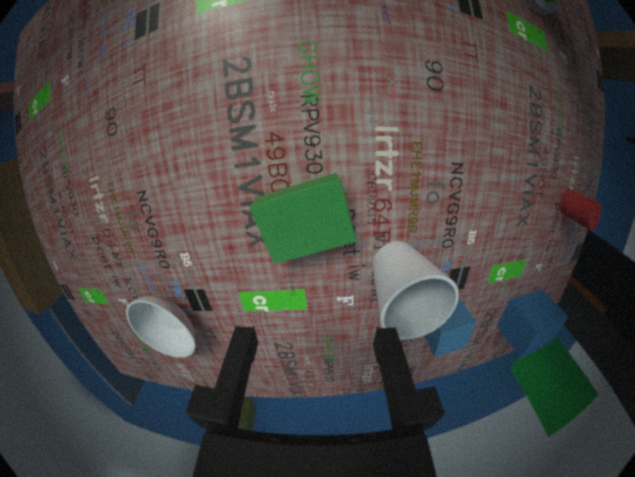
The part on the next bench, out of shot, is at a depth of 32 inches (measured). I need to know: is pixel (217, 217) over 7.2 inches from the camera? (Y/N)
Y
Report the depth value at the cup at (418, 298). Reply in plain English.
Somewhere near 8.8 inches.
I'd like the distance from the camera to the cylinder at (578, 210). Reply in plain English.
Maybe 7.3 inches.
